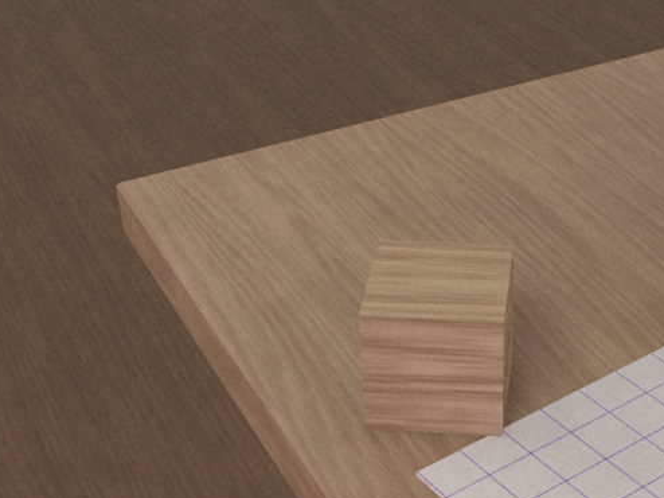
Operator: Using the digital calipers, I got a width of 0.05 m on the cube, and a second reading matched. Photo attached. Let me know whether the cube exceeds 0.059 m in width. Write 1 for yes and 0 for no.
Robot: 0
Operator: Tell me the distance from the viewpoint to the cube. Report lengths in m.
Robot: In camera coordinates, the cube has a depth of 0.451 m.
